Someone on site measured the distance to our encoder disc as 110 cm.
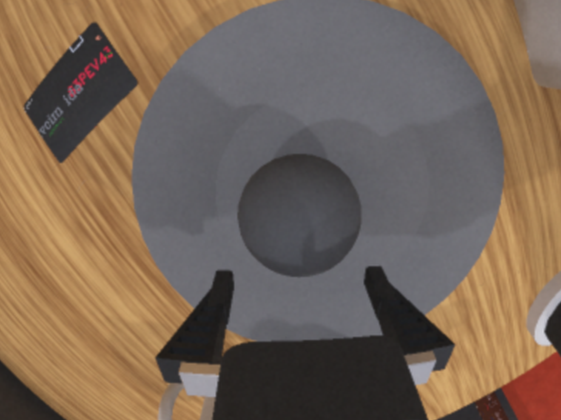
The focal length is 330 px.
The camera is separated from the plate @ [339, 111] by 17.7 cm.
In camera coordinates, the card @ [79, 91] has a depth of 17.6 cm.
